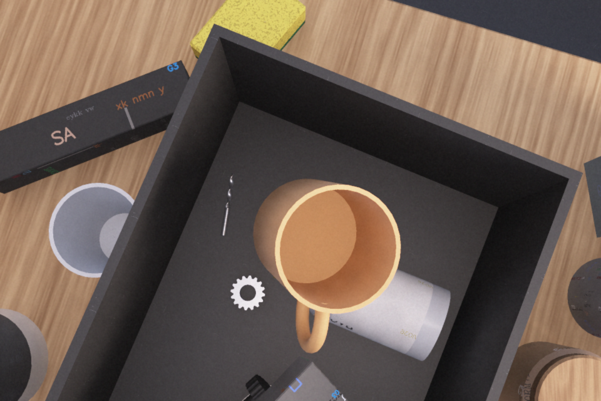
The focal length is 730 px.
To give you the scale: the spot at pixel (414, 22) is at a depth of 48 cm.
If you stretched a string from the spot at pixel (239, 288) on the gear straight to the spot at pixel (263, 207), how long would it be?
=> 7.7 cm
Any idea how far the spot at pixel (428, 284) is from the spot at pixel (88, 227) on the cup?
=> It comes to 20.6 cm.
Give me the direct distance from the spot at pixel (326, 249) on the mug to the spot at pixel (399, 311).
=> I get 5.4 cm.
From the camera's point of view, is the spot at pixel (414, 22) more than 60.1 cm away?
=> no
